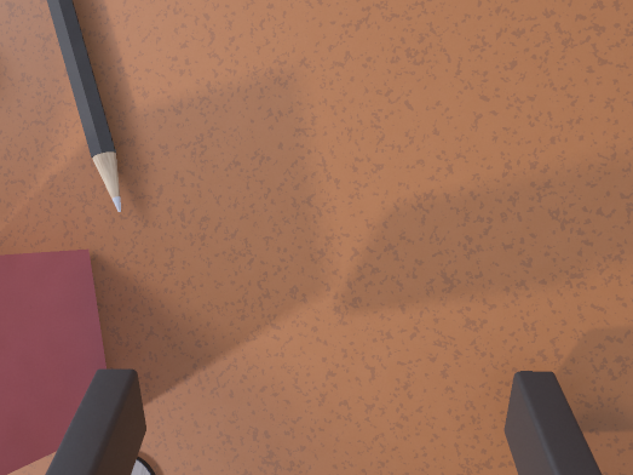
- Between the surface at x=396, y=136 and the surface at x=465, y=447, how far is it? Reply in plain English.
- 82 millimeters or so.
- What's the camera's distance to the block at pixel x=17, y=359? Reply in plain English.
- The block at pixel x=17, y=359 sits about 168 millimeters away.
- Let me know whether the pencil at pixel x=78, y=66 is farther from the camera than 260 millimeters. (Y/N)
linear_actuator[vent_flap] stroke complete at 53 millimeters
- N
